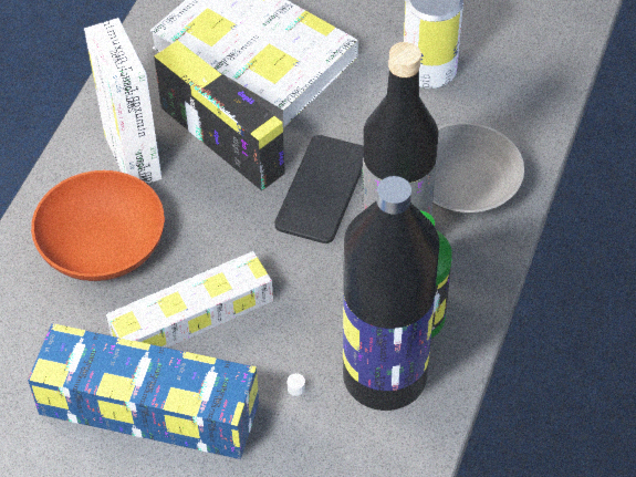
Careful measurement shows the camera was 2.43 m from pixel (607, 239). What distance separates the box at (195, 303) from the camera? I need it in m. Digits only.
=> 1.51
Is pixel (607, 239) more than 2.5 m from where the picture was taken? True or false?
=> False
